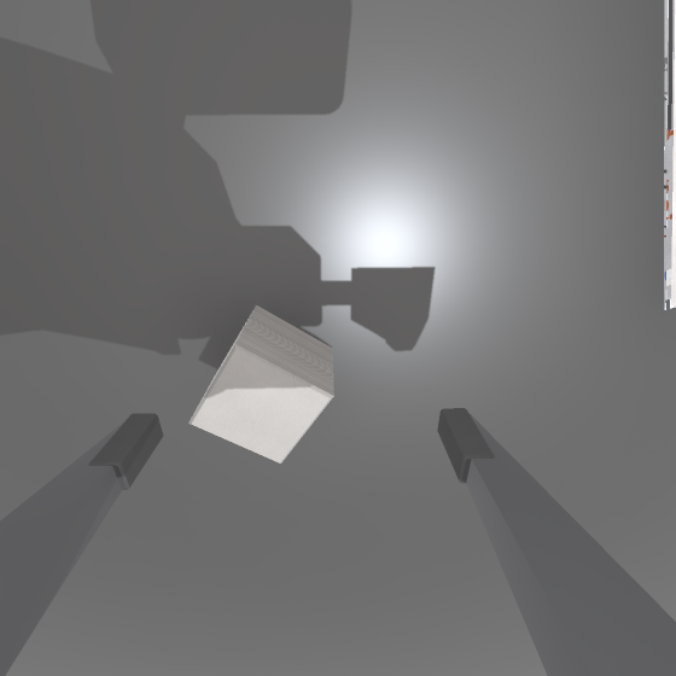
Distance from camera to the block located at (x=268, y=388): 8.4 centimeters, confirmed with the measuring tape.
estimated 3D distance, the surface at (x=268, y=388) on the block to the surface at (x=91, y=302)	6.5 centimeters
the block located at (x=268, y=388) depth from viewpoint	8.4 centimeters
